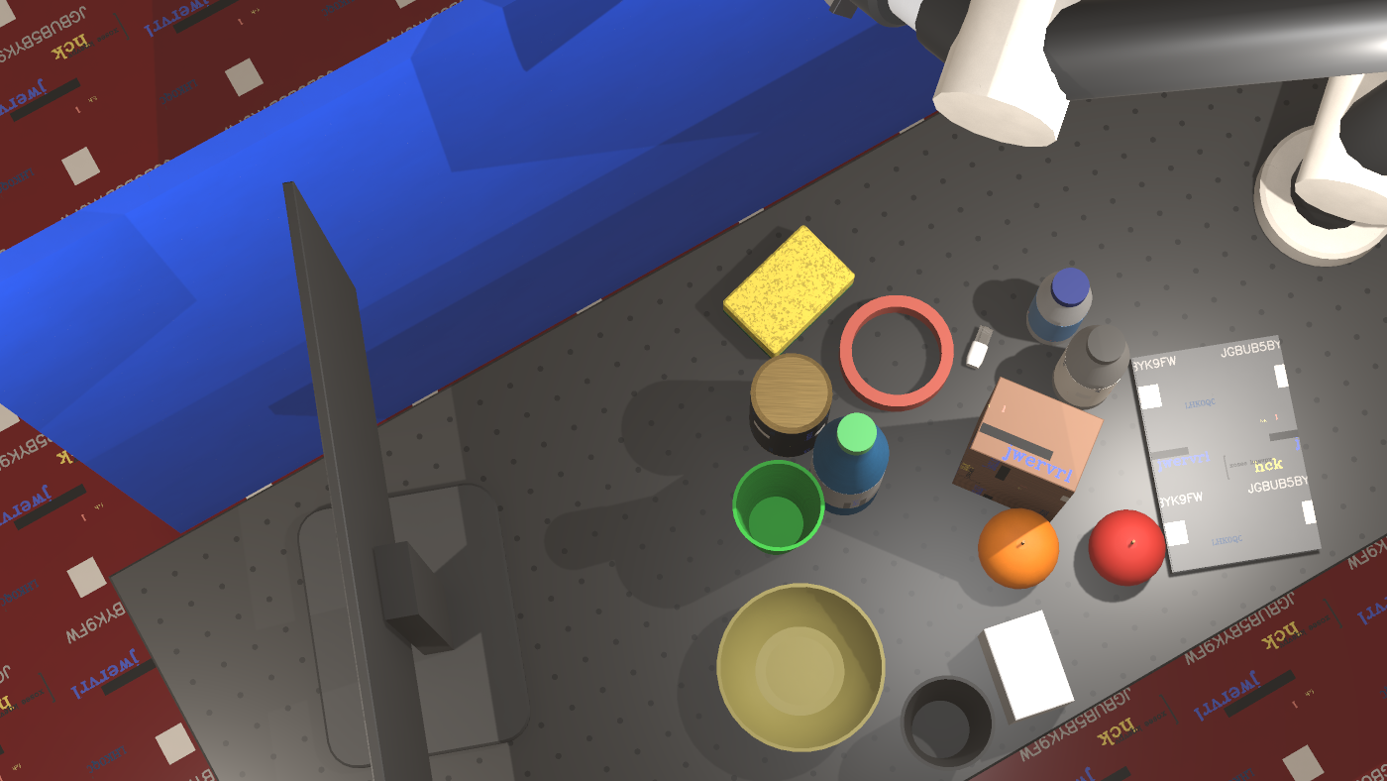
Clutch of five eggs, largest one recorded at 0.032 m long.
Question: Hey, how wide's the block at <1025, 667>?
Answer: 0.06 m

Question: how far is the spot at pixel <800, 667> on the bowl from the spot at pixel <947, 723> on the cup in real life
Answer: 0.13 m

